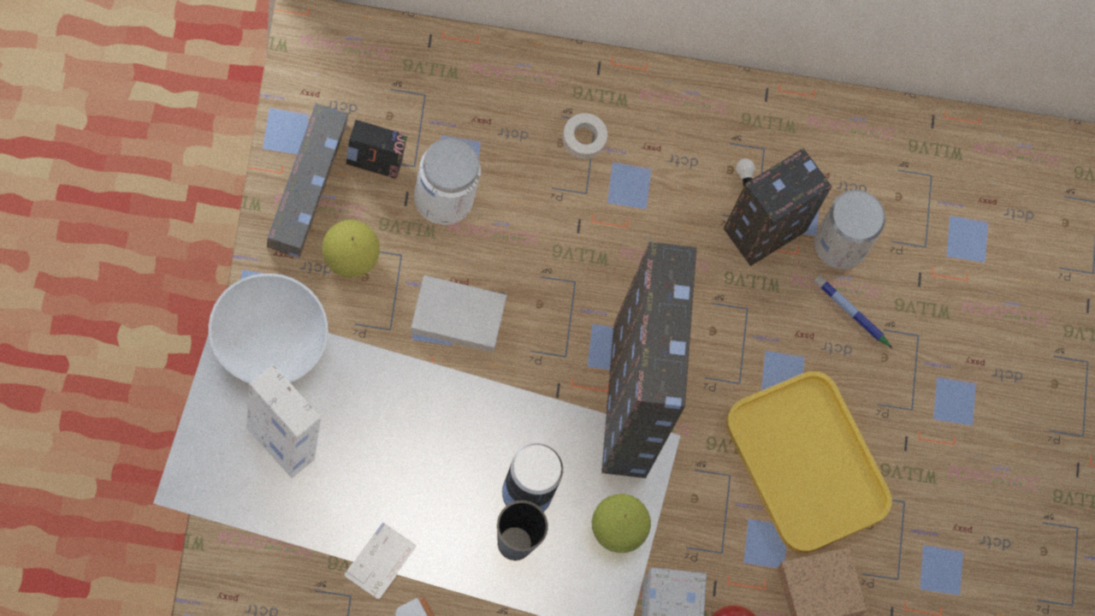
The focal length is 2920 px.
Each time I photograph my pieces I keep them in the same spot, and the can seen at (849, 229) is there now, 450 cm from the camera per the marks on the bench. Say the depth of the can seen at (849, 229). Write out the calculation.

Depth ≈ 450.0 cm (your figure)
Answer: 450.0 cm
